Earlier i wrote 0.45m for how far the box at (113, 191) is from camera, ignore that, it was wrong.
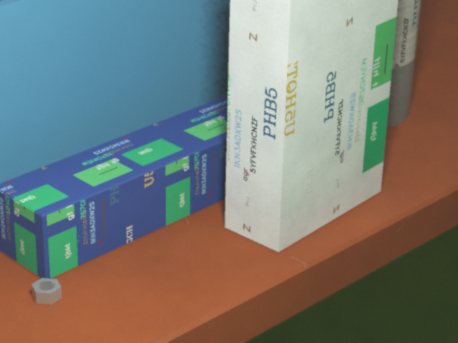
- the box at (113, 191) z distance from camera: 0.623m
